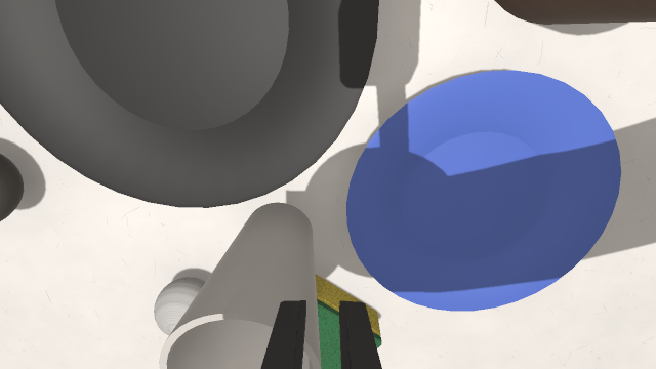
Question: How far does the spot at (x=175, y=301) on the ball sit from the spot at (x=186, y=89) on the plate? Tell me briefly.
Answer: The distance is about 5.2 inches.

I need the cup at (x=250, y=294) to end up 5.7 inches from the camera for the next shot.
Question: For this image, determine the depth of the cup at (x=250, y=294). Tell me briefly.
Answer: Roughly 5.4 inches.

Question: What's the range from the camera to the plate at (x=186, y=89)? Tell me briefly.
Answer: Roughly 7.8 inches.

